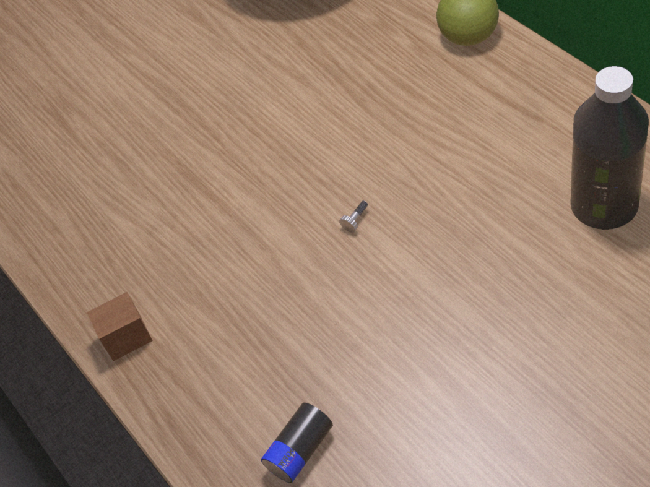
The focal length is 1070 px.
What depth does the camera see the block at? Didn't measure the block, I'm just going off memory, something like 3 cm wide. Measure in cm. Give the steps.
Physical size ~ 4.3 cm
Edges: (98, 337), (140, 316)
Size in pixels = sqrt((140 - 98)**2 + (337 - 316)**2) = 47 px
Depth = focal length * physical size / size in pixels = 1070 * 4.3 / 47 = 97.9 cm
